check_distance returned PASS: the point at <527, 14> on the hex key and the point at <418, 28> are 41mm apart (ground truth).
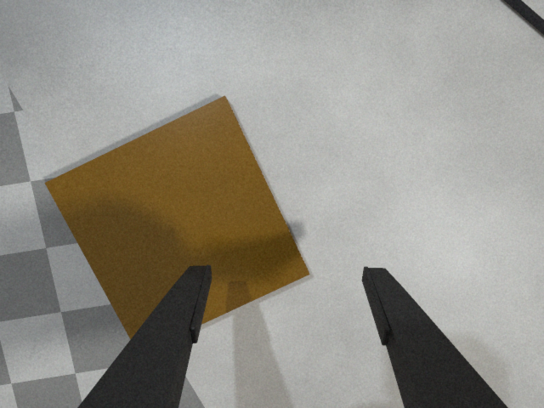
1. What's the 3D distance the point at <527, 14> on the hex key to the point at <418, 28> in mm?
41mm
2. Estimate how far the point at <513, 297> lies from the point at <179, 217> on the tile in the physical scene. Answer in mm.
144mm
